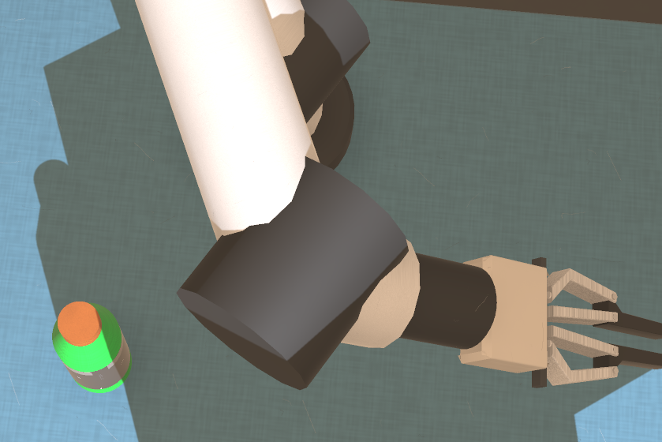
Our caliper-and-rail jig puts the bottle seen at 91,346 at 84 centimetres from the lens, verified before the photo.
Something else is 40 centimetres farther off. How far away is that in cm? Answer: 124
